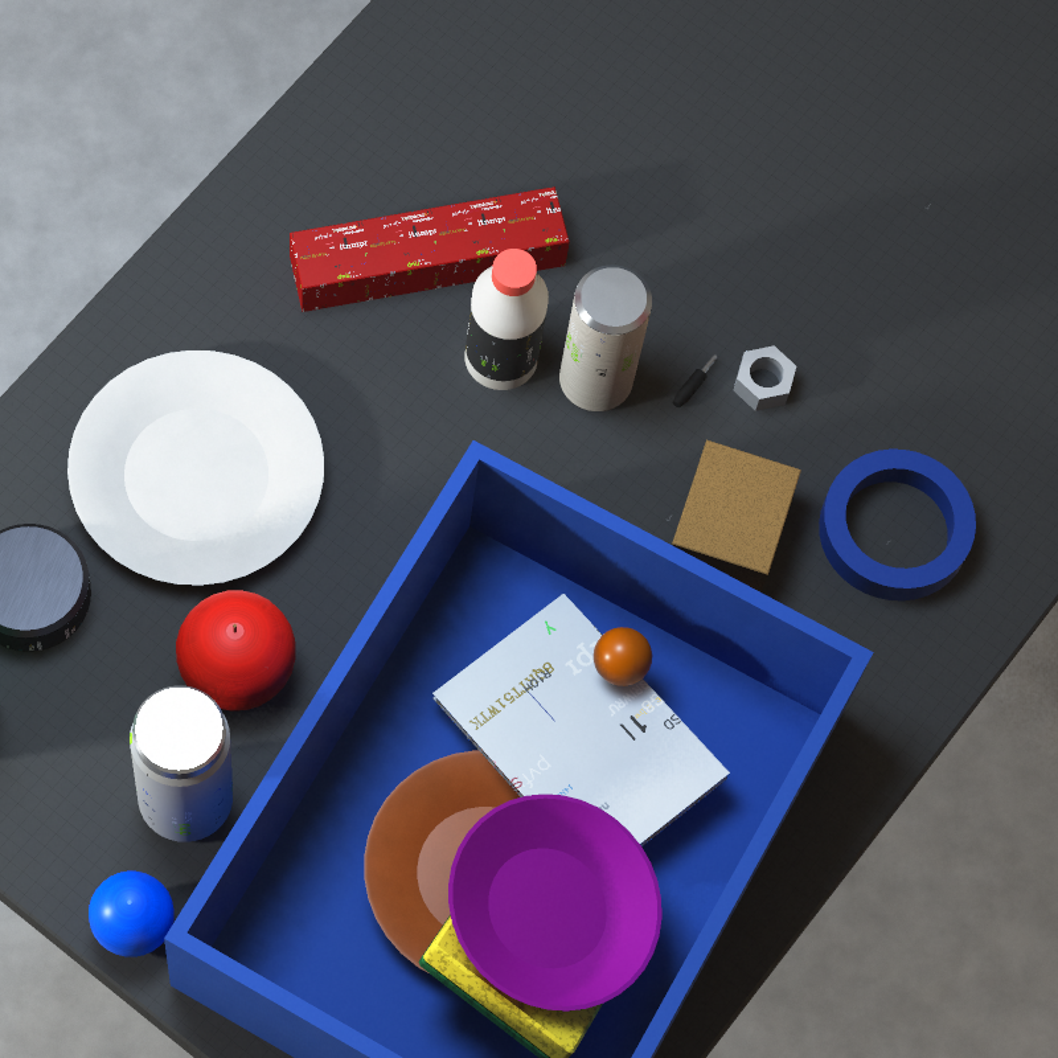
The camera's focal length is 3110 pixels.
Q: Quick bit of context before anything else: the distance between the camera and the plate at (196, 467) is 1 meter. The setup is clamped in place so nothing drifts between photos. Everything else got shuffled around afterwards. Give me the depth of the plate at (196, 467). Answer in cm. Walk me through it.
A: Depth ≈ 100.0 cm (as stated)
Answer: 100.0 cm
